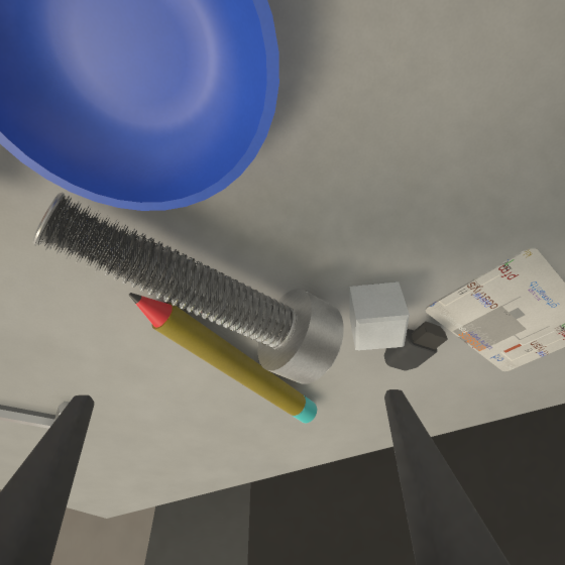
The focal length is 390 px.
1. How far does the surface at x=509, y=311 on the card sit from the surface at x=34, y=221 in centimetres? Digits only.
21.5
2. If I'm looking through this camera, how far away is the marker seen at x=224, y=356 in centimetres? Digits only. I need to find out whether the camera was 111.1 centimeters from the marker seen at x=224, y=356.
19.5
